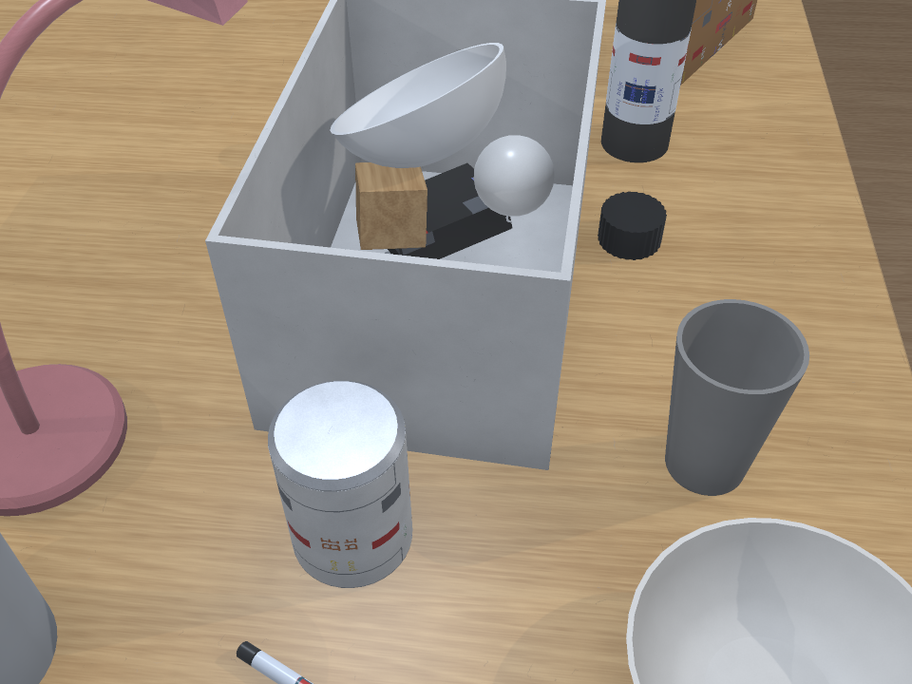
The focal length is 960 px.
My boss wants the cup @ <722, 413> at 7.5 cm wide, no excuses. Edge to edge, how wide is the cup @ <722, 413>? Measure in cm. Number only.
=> 6.5
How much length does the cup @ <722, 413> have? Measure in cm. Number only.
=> 12.1
